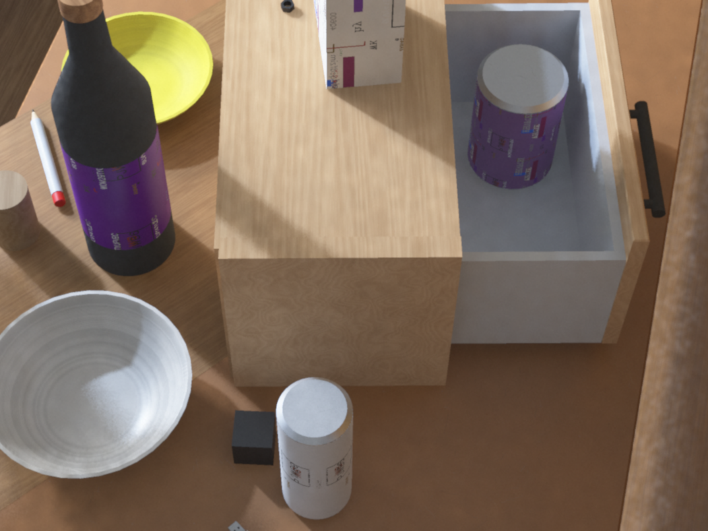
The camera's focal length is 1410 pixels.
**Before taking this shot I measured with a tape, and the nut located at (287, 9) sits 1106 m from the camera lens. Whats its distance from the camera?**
About 1106 mm, going by the photo. Is 1106 m a typo?

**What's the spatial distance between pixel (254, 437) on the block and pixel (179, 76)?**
396 mm

